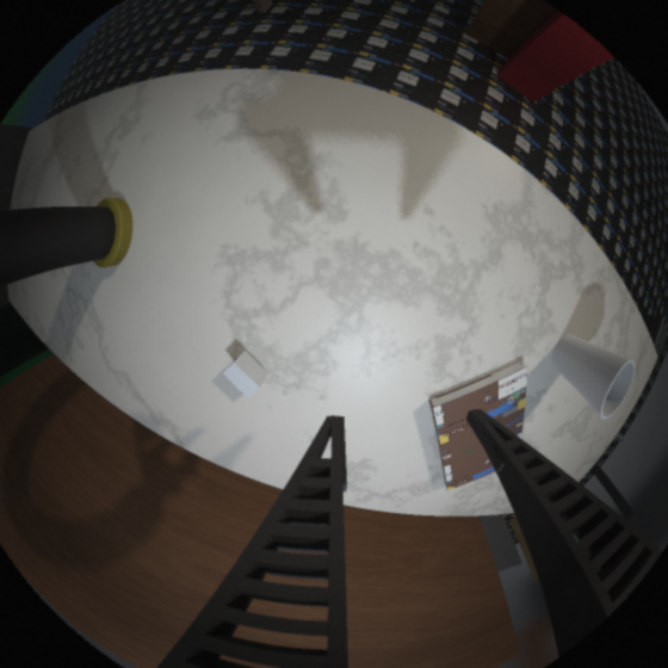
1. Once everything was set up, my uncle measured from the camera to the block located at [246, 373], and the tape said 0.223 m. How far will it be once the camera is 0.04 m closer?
0.183 m
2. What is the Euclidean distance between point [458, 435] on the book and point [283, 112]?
0.4 m
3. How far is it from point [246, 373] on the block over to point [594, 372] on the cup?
0.366 m
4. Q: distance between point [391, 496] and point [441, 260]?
0.346 m
